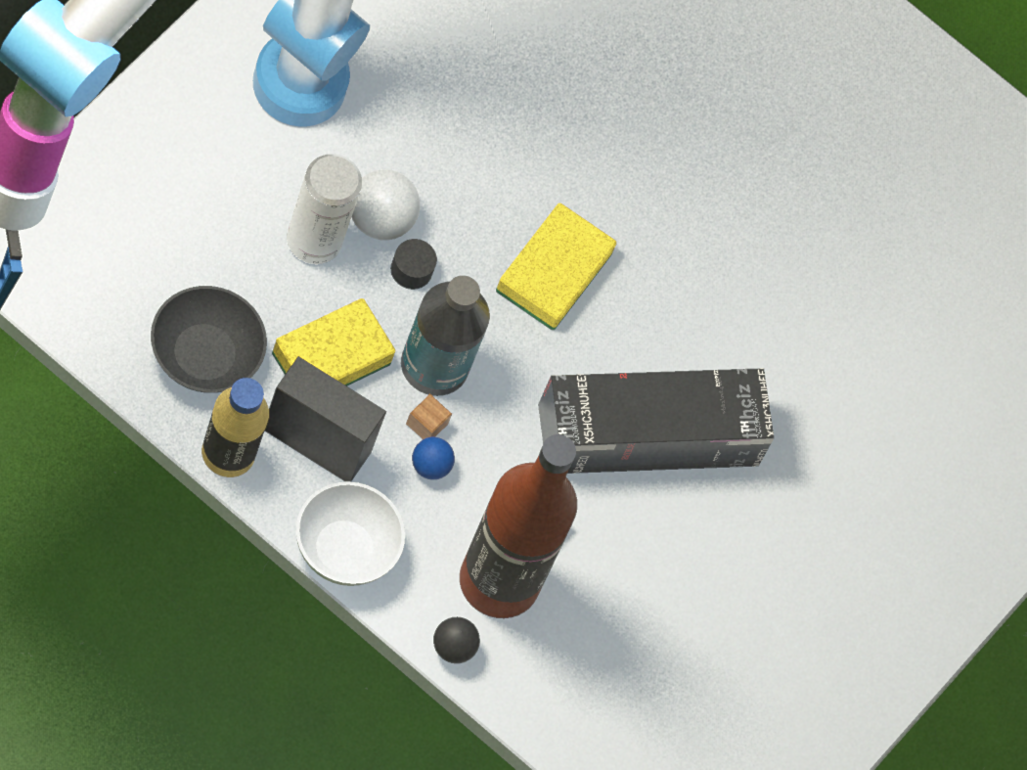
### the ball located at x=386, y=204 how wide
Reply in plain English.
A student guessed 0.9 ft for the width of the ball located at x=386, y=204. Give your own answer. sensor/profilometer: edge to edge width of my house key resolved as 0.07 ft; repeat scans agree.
I'd estimate 0.2 ft.

